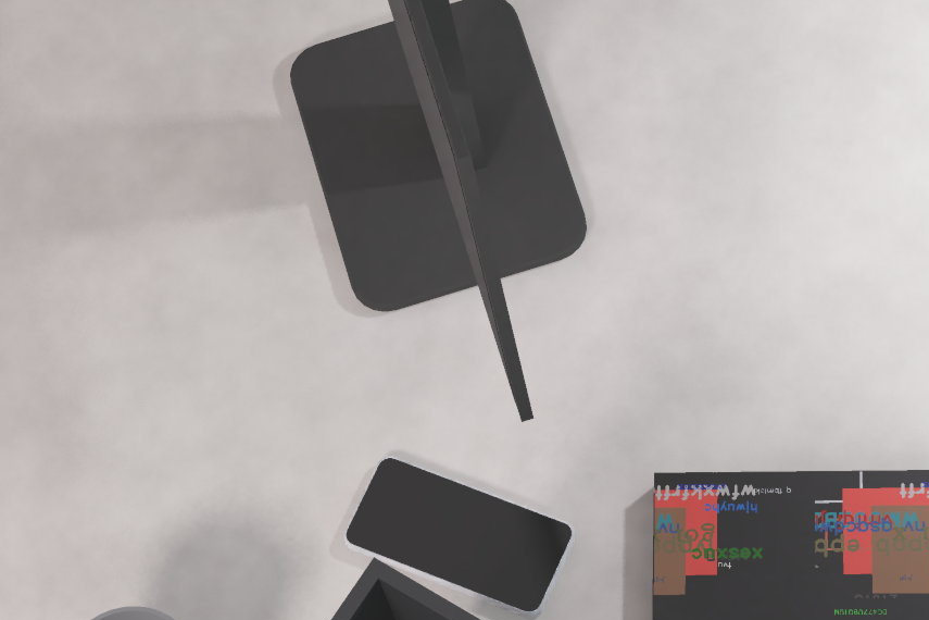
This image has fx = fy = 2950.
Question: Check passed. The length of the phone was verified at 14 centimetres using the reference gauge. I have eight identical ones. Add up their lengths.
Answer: 112 centimetres

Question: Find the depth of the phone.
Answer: approx. 190 centimetres

